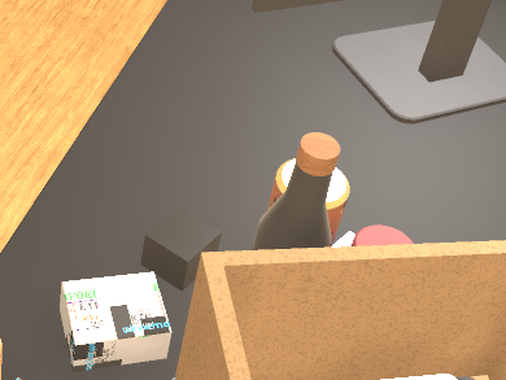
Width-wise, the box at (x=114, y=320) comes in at 3 in.
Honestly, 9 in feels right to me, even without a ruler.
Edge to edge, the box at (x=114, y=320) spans 3 in.
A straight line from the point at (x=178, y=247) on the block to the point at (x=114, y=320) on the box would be 4 in long.
